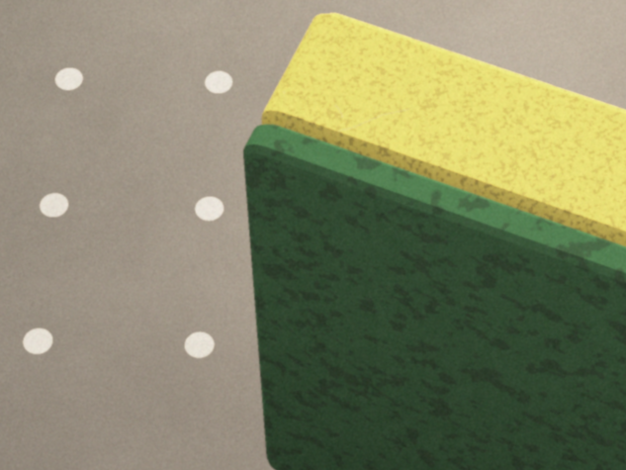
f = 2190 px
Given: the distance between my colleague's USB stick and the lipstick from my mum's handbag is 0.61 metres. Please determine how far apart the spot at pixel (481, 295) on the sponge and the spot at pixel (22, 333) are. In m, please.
It's about 0.43 metres.
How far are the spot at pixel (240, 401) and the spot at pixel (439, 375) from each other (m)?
It's about 0.37 metres.
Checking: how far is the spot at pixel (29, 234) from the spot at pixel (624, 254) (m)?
approx 0.47 metres
